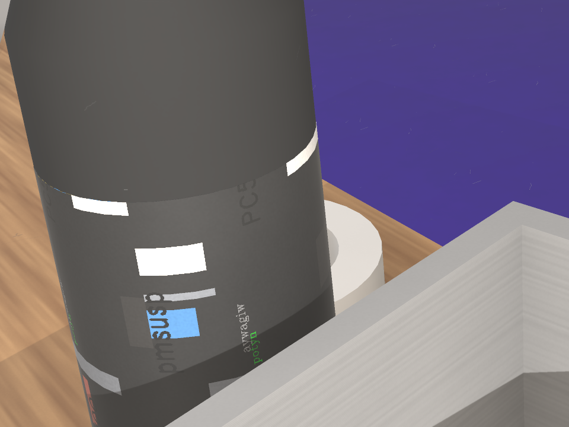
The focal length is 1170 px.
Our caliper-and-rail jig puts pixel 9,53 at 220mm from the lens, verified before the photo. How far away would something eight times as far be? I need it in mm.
1760mm
